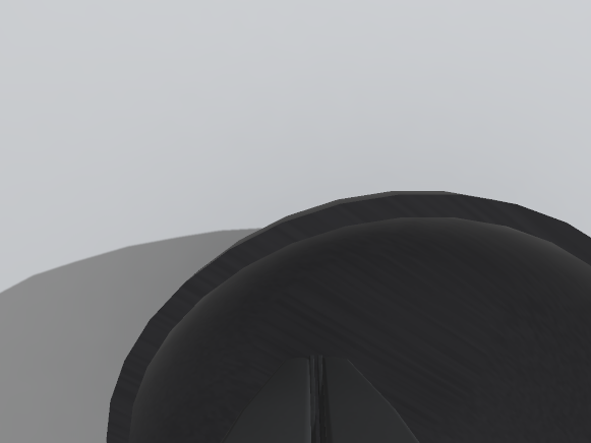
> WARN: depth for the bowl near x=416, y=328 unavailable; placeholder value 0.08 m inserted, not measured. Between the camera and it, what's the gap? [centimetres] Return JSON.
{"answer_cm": 10.5}
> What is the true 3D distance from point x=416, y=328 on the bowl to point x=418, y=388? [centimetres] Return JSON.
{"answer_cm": 1.3}
